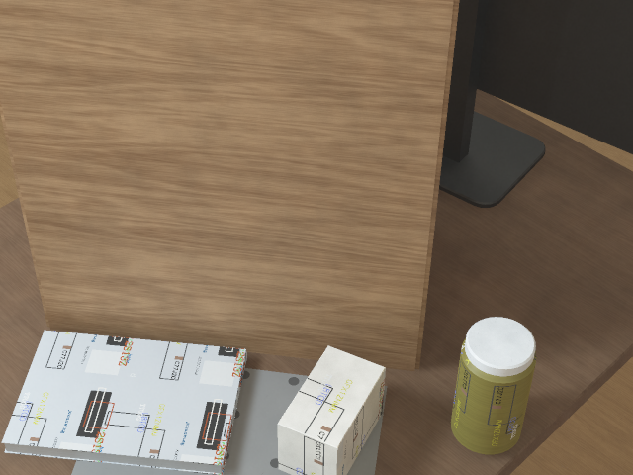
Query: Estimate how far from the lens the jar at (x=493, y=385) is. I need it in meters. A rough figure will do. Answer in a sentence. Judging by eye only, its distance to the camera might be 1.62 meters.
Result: The depth of the jar at (x=493, y=385) is 1.18 meters.
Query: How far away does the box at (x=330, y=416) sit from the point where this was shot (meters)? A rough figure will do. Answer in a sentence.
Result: The camera is separated from the box at (x=330, y=416) by 1.2 meters.
